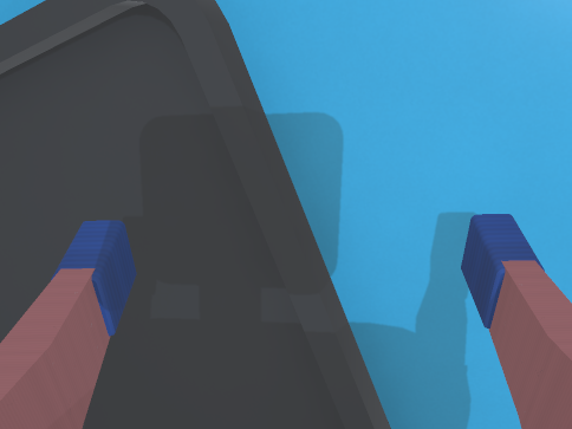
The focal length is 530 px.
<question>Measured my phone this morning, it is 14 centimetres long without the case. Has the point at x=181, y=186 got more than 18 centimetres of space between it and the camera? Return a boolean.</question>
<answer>false</answer>
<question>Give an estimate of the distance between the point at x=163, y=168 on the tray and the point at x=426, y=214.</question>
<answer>About 6 centimetres.</answer>
